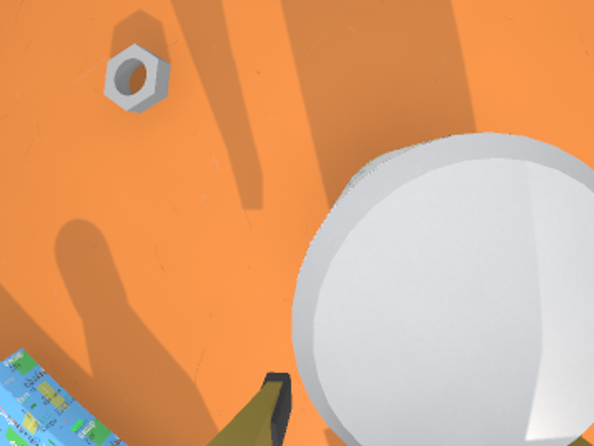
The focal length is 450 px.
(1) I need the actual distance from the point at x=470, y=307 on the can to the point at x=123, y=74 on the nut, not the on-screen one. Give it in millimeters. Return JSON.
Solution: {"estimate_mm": 180}
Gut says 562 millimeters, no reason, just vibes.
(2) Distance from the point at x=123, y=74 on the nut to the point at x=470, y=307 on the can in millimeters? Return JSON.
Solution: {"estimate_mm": 180}
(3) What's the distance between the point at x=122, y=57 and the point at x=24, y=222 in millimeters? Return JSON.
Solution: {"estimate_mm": 104}
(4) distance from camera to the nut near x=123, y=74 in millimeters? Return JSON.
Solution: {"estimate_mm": 186}
